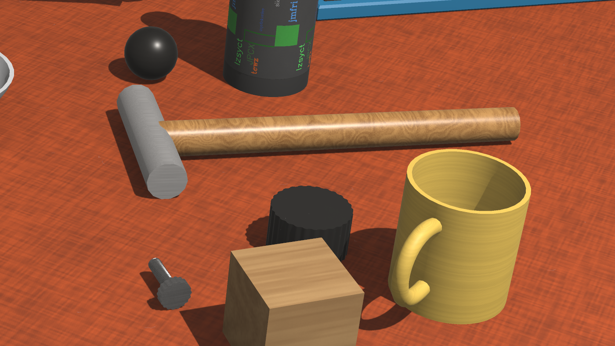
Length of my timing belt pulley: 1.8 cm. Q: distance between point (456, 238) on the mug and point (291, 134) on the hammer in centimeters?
I get 20.3 cm.
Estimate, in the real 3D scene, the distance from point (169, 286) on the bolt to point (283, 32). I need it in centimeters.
The distance is about 28.9 cm.
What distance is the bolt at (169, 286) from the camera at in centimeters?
About 79.3 cm from the camera.
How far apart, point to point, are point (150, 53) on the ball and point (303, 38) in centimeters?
approx 11.3 cm
